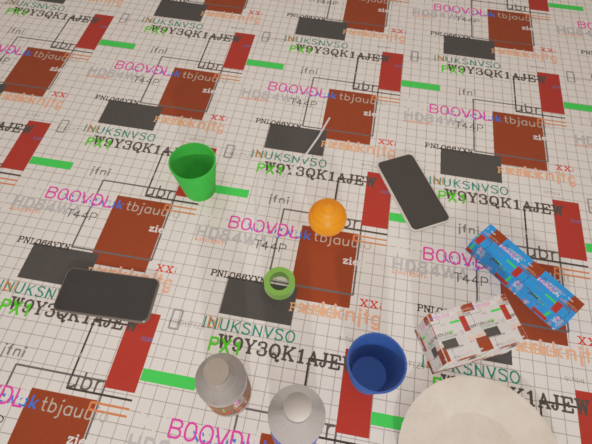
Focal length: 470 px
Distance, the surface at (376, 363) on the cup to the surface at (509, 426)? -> 200 mm
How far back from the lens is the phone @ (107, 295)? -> 740 mm
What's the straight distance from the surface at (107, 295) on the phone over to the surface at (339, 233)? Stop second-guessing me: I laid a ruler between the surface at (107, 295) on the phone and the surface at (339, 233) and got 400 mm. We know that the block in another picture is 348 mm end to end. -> 400 mm
